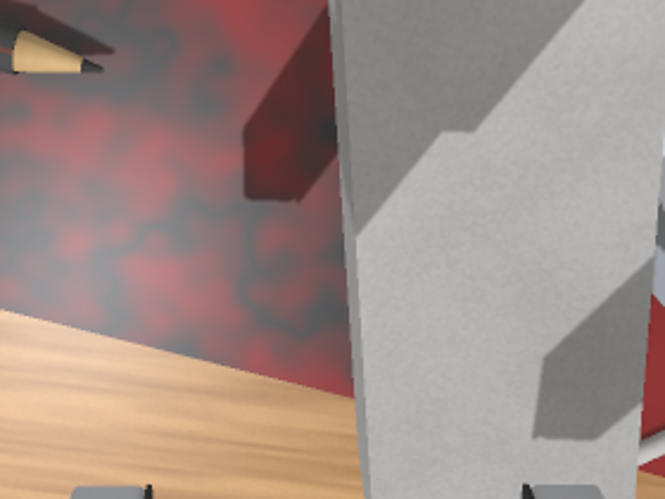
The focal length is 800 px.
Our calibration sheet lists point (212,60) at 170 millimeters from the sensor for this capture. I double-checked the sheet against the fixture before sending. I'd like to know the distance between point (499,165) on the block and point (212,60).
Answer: 71 millimeters
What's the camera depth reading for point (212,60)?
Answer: 170 millimeters
